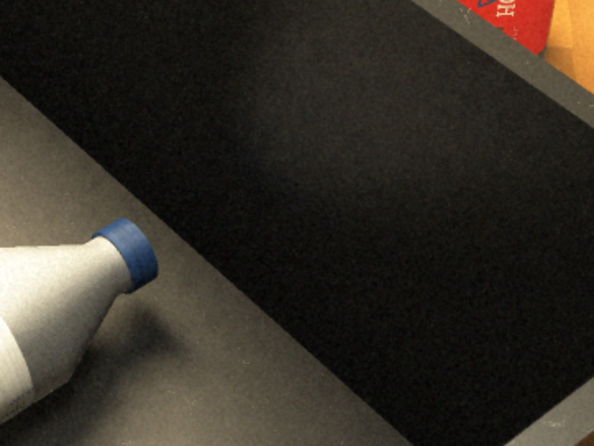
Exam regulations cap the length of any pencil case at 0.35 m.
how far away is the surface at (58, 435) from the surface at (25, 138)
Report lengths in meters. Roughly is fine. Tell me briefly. Somewhere around 0.18 m.
